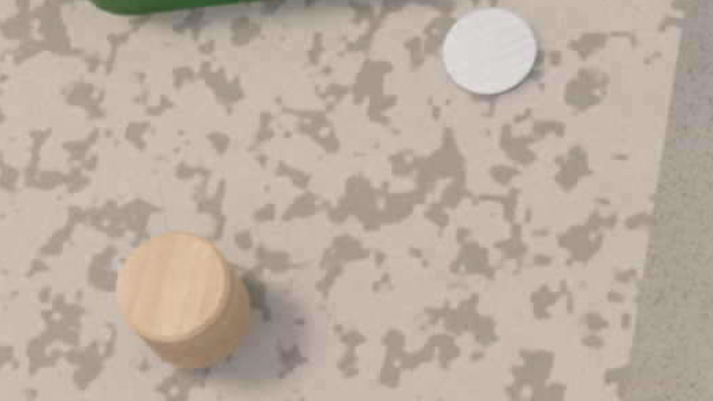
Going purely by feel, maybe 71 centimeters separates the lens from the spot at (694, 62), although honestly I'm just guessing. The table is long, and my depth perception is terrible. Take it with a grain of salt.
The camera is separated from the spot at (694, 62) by 133.6 centimeters.
